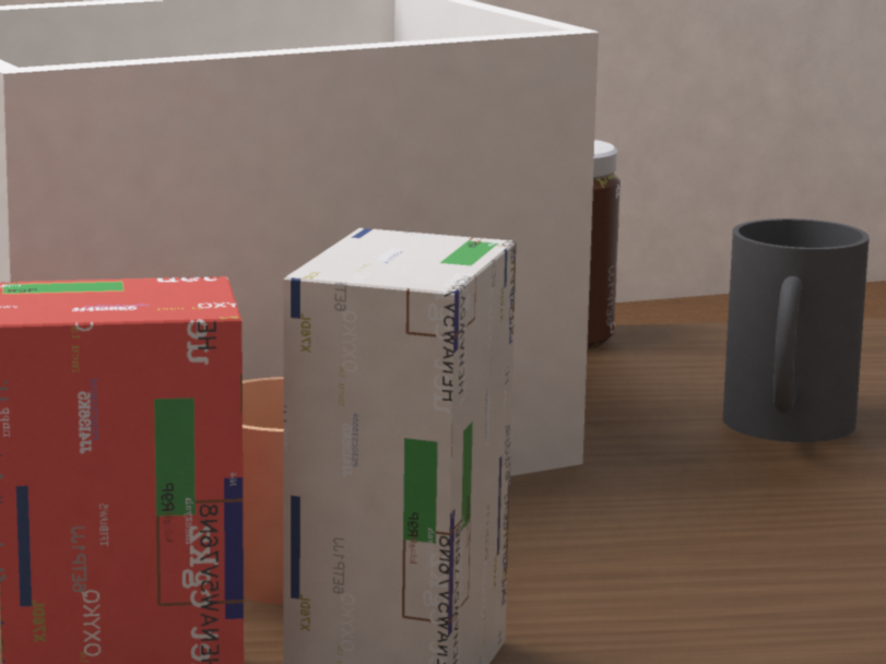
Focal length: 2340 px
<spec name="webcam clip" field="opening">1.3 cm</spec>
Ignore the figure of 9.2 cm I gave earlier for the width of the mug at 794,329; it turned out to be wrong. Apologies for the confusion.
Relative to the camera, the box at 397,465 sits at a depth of 86.8 cm.
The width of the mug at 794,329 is 6.9 cm.
